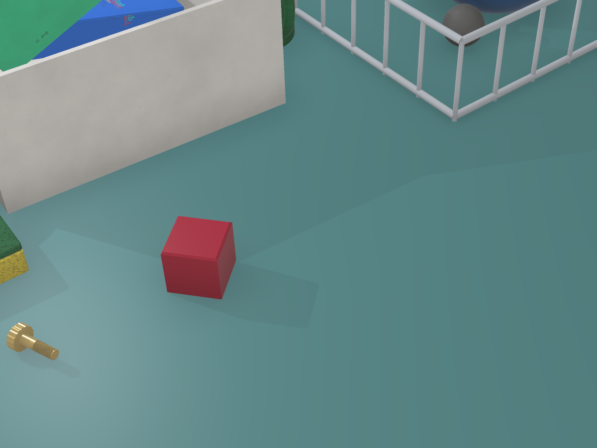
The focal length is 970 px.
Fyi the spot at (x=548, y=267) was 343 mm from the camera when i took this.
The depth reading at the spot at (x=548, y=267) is 343 mm.
